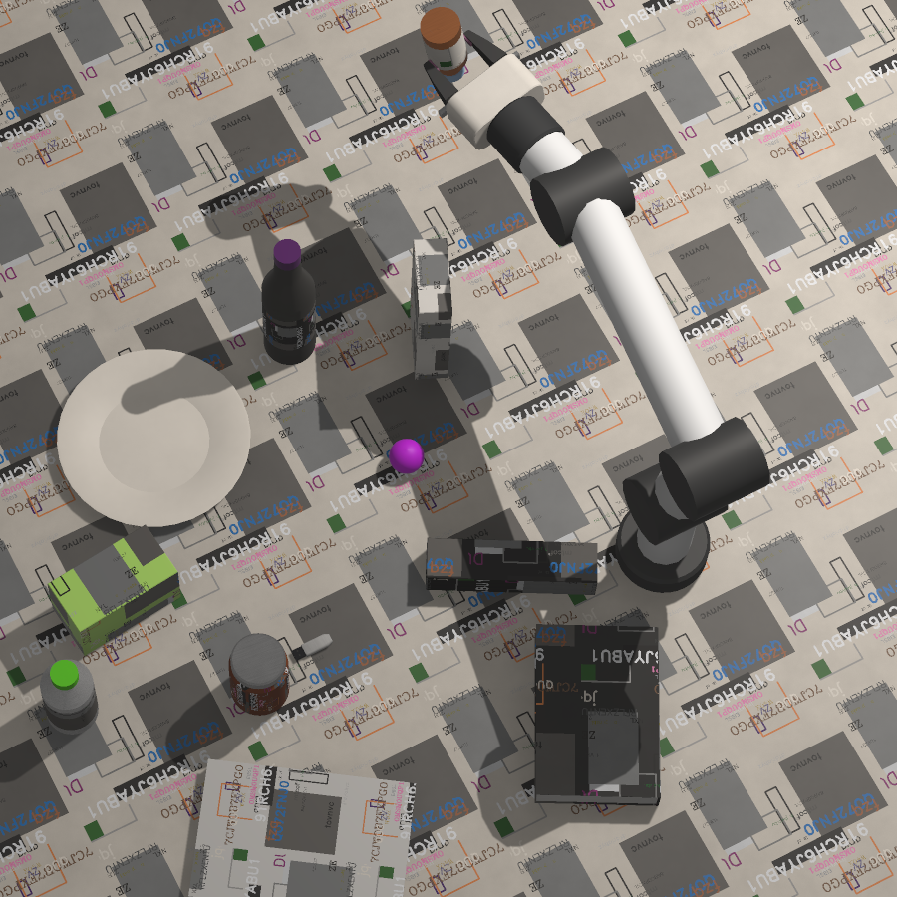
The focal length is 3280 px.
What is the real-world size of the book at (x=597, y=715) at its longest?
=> ~20 centimetres
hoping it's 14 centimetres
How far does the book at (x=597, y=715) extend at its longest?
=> ~20 centimetres
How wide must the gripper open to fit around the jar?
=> ~6 centimetres
